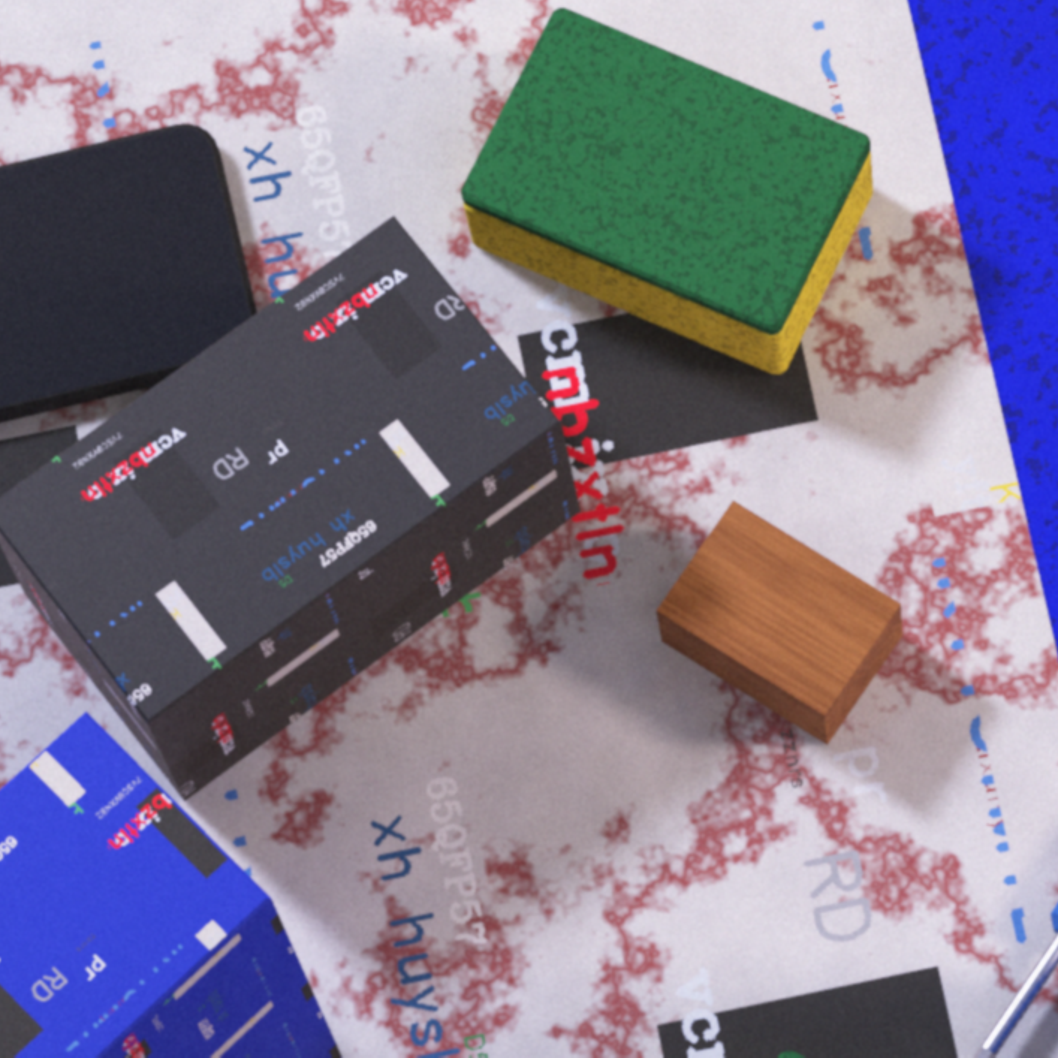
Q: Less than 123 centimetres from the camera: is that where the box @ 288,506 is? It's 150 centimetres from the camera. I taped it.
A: no
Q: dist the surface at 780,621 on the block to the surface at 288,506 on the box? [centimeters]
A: Straight line: 13 centimetres.
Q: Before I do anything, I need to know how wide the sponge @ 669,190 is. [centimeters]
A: 7 centimetres wide.
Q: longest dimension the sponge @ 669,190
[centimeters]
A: 10 centimetres.
